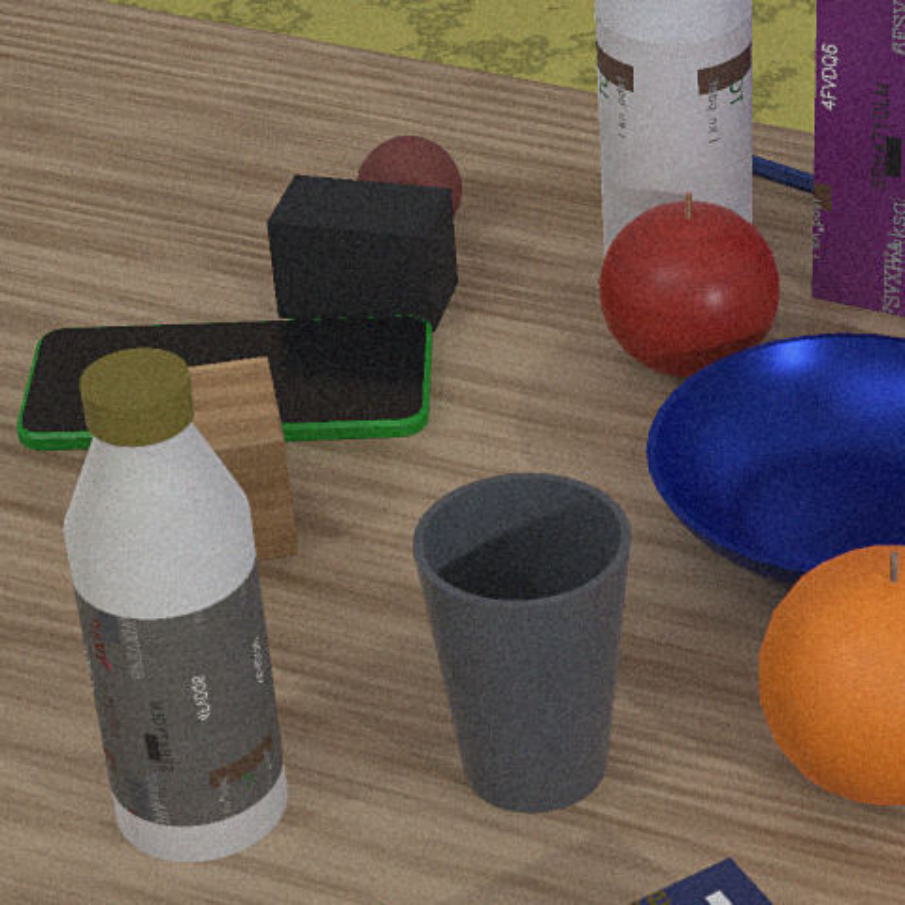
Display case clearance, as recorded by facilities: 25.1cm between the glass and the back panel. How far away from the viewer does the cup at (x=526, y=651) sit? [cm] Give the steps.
Actual size: about 5.5 cm
Edge pixels: (434, 642), (619, 642)
Size in the image = 619 - 434 = 185 px
Focal length: about 2760 px
Distance = focal length * actual size / size in the image = 2760 * 5.5 / 185 = 82.1 cm
